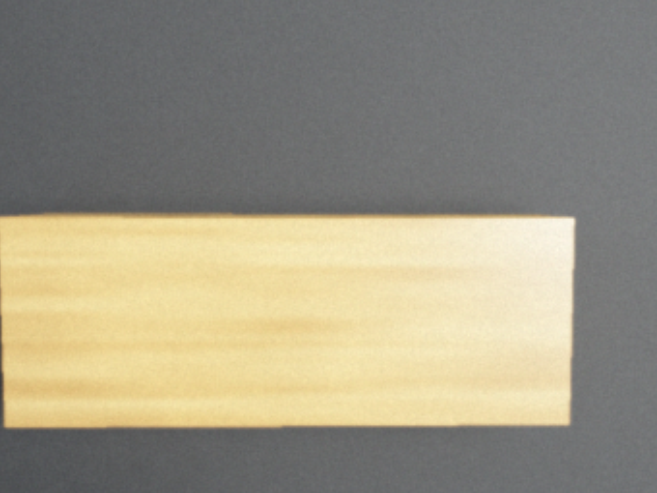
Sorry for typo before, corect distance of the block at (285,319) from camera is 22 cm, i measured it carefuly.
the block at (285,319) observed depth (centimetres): 22
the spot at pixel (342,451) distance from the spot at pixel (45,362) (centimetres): 7.3
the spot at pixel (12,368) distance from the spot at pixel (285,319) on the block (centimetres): 5.2
